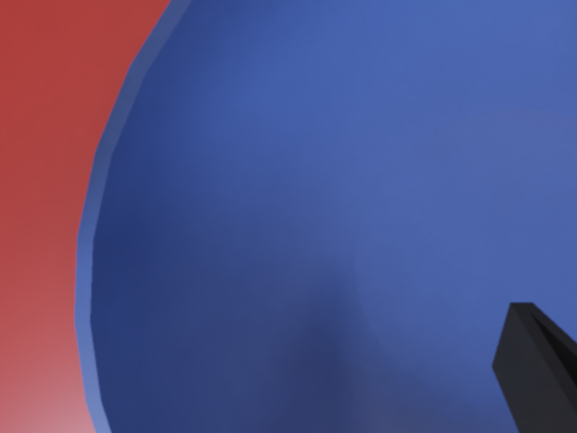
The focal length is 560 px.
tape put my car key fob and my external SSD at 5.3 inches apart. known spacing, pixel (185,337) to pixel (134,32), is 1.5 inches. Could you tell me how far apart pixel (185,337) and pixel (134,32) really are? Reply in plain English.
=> 1.5 inches, as you mentioned.
